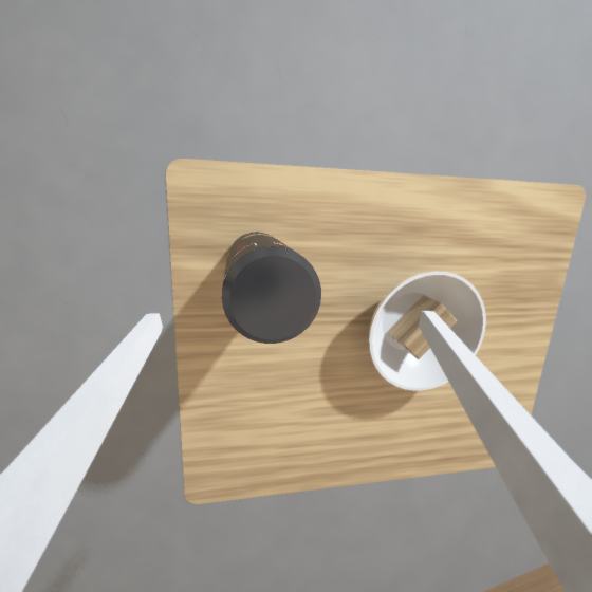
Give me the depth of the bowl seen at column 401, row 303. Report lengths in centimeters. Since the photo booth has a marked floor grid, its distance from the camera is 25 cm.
25 cm

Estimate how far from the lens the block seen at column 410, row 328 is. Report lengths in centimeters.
23.5 cm

